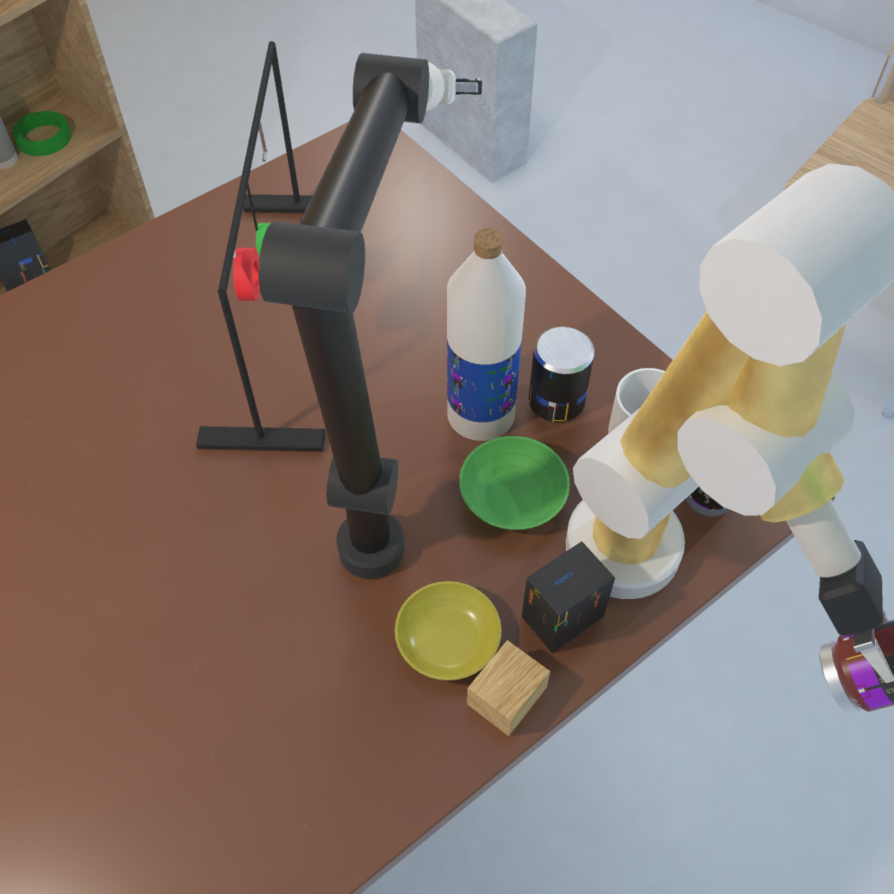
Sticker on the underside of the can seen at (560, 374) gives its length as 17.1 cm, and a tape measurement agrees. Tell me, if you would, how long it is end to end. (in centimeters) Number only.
17.1

